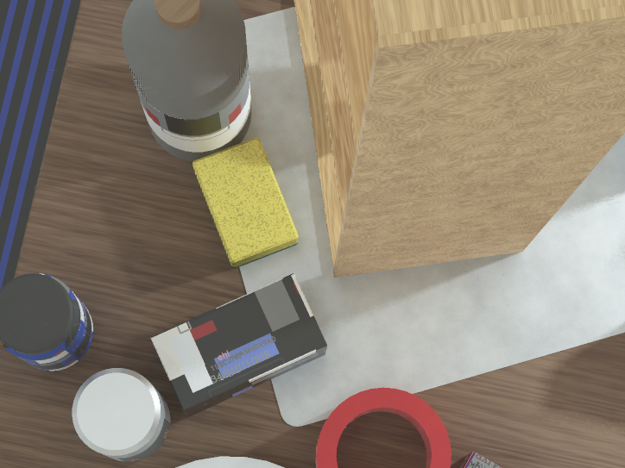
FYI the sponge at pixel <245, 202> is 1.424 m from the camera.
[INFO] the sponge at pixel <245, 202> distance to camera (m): 1.424
